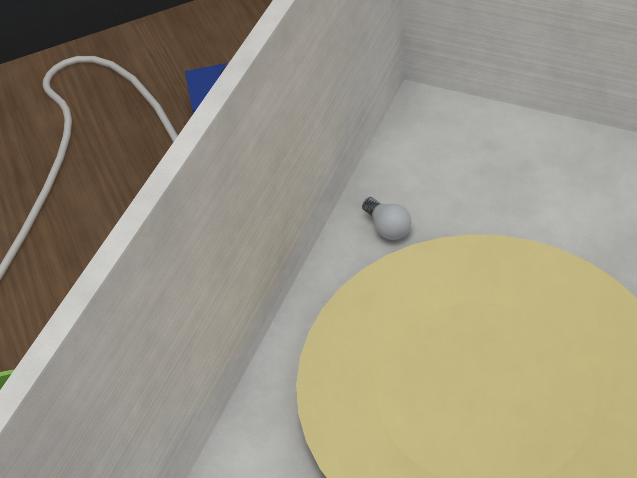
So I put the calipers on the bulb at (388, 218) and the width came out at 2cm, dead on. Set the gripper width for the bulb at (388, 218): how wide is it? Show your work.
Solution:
True size: about 2.0 cm (as stated)
Answer: 2.0 cm
